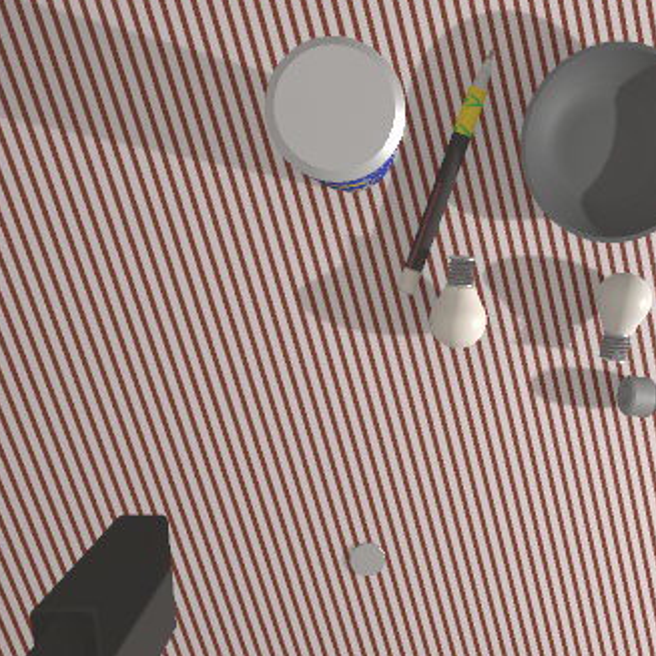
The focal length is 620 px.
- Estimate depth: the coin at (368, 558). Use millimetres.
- approx. 409 millimeters
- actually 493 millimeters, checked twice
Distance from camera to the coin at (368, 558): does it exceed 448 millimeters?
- yes
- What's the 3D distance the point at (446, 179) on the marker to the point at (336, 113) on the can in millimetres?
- approx. 164 millimeters
